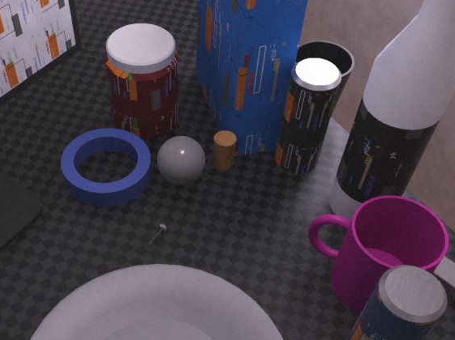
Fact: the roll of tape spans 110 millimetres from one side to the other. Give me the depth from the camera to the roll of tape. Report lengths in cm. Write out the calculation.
True size = 11.0 cm (given)
Edges: (61, 167), (150, 167)
Apparent size = 150 - 61 = 89 px
Focal length ≈ 570 px
Distance = focal length * true size / apparent size = 570 * 11.0 / 89 = 70.4 cm
